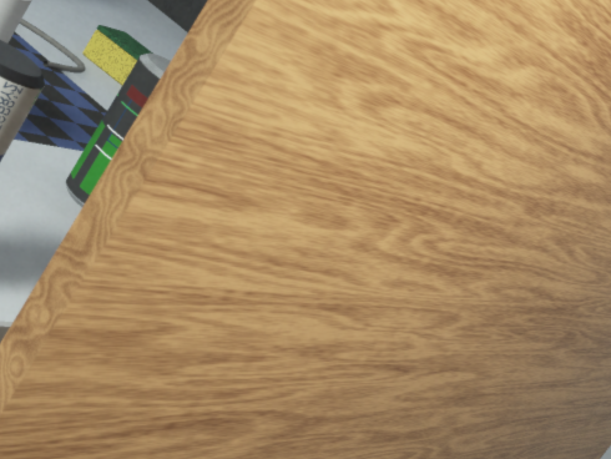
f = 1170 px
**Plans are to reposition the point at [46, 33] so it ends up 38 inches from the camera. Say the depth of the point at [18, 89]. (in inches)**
23 inches

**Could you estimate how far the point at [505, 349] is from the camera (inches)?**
36.7 inches

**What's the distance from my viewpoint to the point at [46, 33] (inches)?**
51.2 inches

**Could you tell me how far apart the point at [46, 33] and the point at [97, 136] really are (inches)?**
18.6 inches

